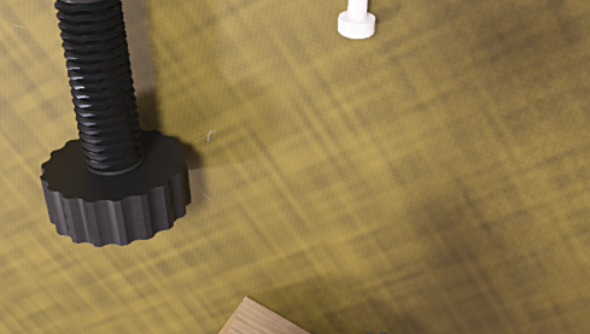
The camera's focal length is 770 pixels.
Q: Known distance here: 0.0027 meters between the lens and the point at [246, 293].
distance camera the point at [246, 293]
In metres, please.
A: It looks closer to 0.32 meters, so I'd double-check that 0.0027 meters.
